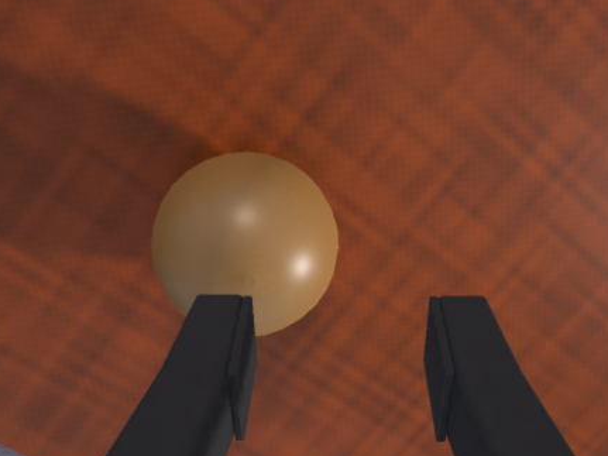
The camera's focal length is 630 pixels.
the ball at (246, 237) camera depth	0.13m
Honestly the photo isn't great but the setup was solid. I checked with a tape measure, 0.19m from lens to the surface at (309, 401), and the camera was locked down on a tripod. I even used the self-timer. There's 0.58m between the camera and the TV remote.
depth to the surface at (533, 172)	0.17m
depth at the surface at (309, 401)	0.19m
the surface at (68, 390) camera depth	0.18m
